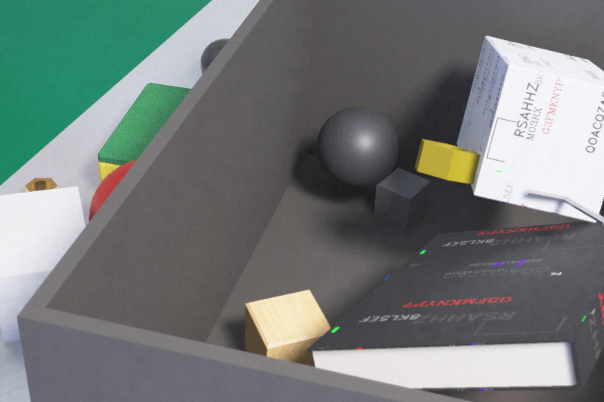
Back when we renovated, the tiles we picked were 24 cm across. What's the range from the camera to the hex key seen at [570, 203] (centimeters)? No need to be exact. ~57 cm
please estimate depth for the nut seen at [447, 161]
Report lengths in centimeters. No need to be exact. ~59 cm
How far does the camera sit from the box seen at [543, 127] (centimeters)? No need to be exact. ~58 cm
